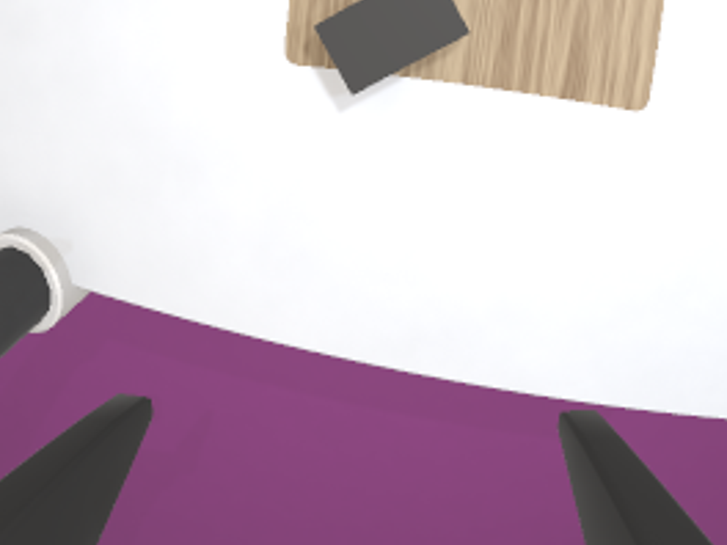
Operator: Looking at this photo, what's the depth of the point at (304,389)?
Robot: ~62.3 in
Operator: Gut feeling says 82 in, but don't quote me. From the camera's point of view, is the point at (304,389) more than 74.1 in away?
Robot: no
